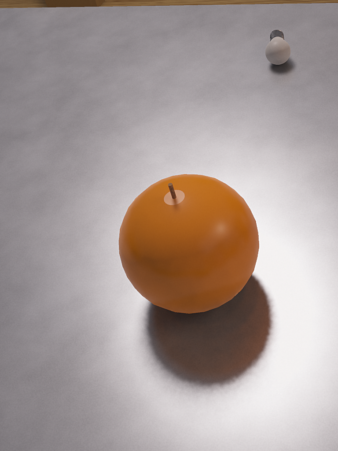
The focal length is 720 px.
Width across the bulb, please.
2 cm
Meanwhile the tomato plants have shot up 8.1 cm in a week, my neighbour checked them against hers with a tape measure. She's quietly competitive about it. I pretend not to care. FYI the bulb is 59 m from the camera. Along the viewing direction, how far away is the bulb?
Roughly 59.1 cm. The 59 m figure must have the wrong number or unit.
